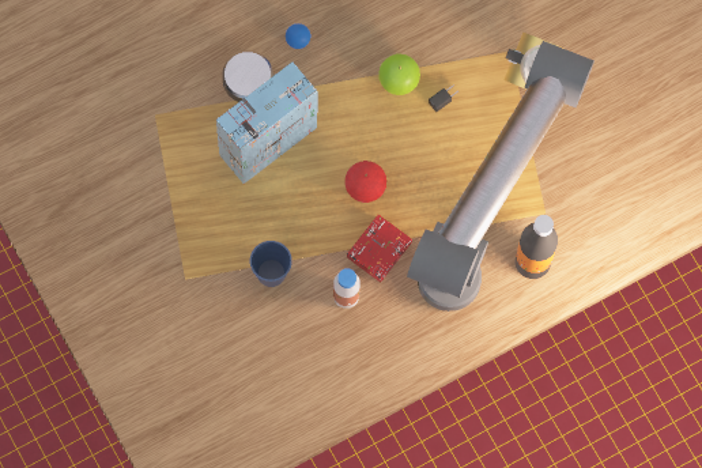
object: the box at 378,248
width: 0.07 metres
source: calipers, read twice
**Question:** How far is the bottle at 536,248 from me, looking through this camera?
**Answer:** about 4.51 metres

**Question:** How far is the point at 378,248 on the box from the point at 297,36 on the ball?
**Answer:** about 0.38 metres

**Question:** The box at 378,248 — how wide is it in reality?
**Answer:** 0.07 metres

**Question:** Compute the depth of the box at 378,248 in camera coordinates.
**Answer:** about 4.64 metres

